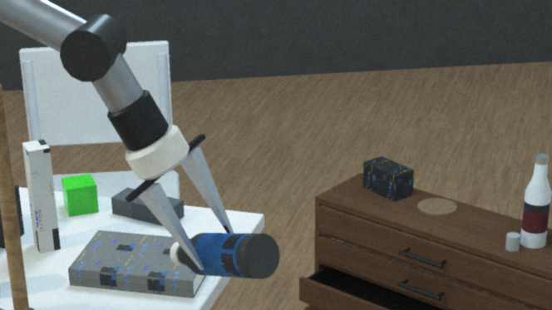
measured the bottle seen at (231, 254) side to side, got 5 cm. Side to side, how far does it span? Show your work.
True size ~ 5.0 cm (from the question)
There's nothing to calculate: the width is 5.0 cm.
